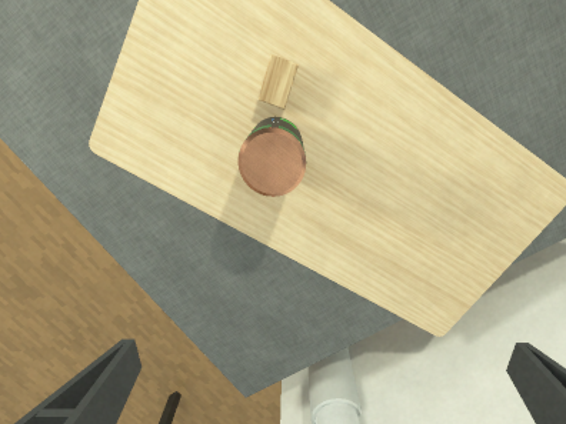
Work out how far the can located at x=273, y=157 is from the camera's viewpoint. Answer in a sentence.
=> The depth of the can located at x=273, y=157 is 37.2 cm.
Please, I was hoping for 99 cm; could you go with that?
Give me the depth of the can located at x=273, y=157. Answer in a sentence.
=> The camera sees the can located at x=273, y=157 at a depth of 37.2 cm.
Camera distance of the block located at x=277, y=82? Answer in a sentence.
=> In camera coordinates, the block located at x=277, y=82 has a depth of 44.2 cm.
